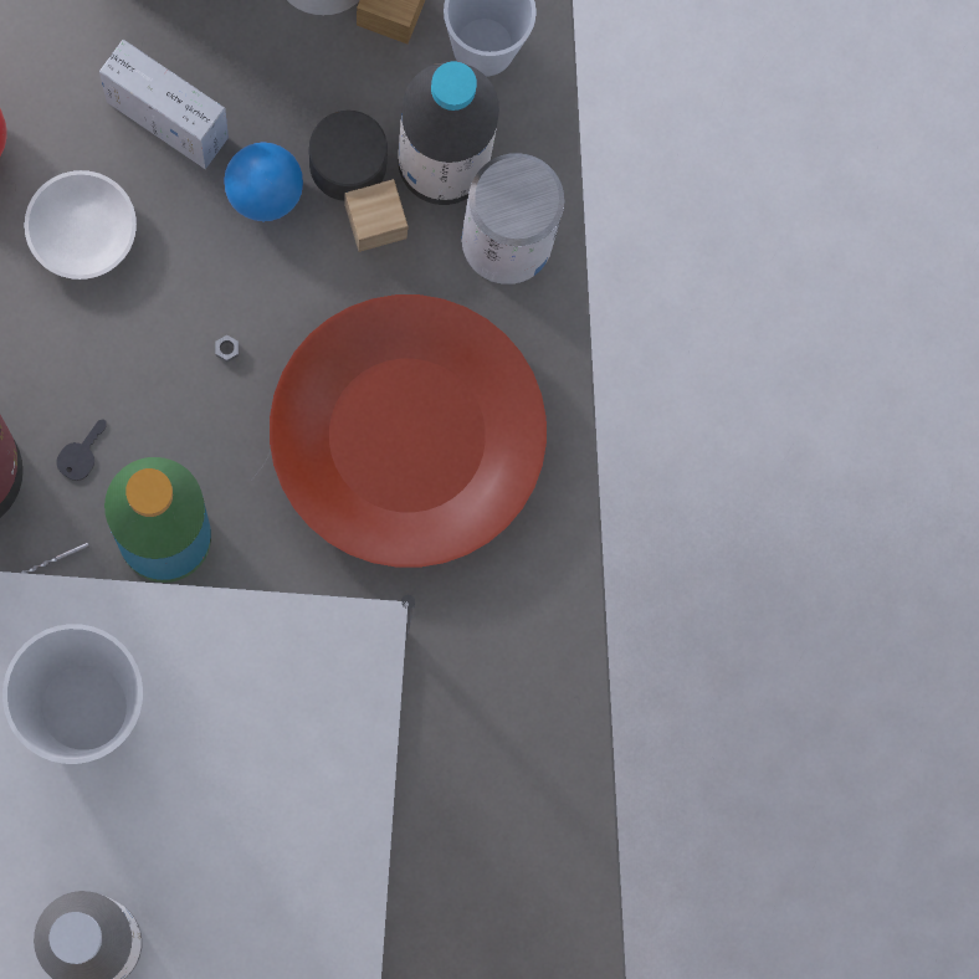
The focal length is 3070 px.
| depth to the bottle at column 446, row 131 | 2.08 metres |
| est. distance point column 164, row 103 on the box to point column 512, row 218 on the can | 0.26 metres |
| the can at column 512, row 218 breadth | 0.06 metres |
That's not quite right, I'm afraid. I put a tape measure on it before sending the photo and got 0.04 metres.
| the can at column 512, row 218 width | 0.04 metres |
